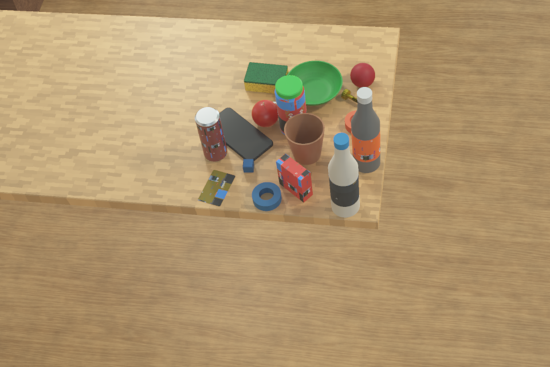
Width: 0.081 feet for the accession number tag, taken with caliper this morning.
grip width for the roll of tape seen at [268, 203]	0.2 feet
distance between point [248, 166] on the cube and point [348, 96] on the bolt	1 foot
